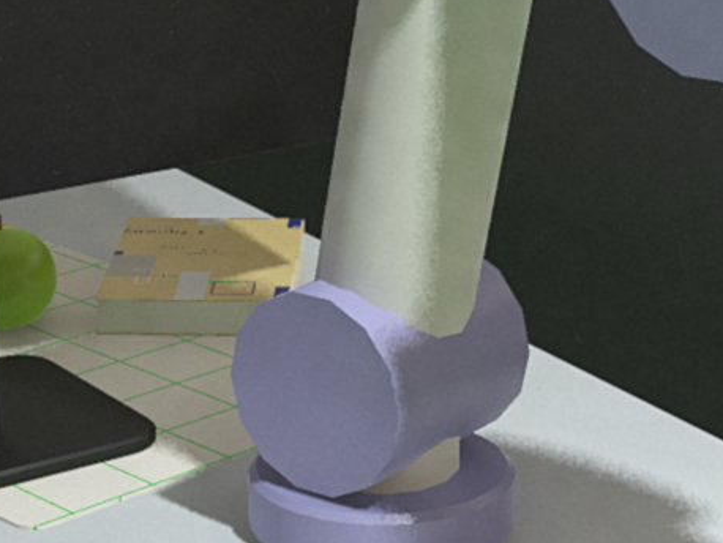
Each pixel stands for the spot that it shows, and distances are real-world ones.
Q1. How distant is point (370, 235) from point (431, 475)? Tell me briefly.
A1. ~13.8 cm

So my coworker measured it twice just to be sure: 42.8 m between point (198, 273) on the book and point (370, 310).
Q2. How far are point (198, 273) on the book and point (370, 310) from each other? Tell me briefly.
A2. 42.8 m can't be right. It looks like about 42.8 cm.

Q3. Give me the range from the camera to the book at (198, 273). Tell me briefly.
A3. It's 159.1 cm away.

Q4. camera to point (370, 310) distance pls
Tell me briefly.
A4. Its depth is about 117.9 cm.

